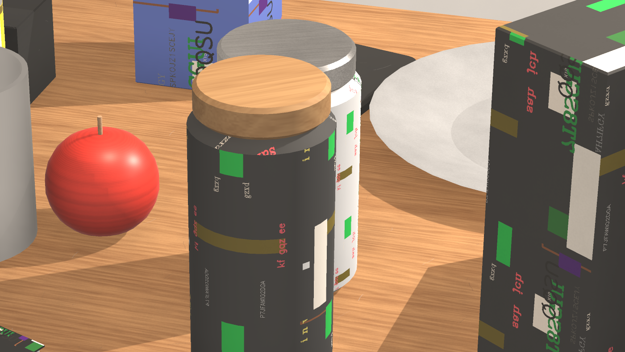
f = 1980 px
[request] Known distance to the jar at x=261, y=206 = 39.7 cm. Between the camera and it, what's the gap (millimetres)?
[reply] 397
